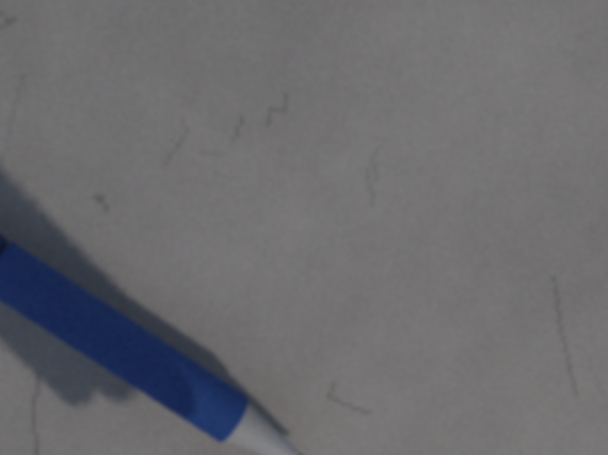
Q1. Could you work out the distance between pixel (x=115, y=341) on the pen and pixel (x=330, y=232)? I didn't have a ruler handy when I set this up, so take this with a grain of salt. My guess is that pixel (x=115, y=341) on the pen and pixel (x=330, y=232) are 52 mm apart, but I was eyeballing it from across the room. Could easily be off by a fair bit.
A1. around 48 mm

